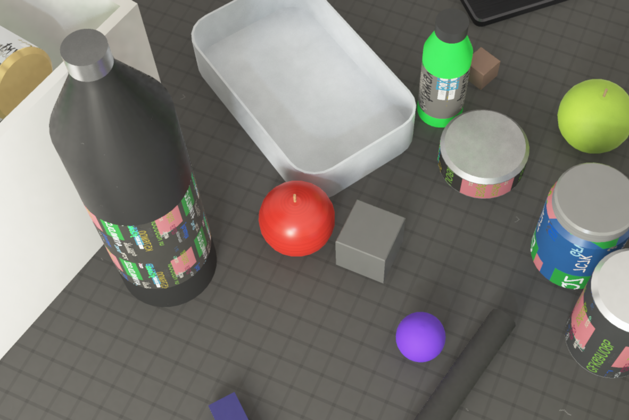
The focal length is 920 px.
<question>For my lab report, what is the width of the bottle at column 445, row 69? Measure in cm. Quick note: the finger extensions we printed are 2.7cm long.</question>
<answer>4.5cm</answer>
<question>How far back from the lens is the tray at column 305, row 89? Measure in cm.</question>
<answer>94.5cm</answer>
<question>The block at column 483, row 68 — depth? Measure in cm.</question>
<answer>93cm</answer>
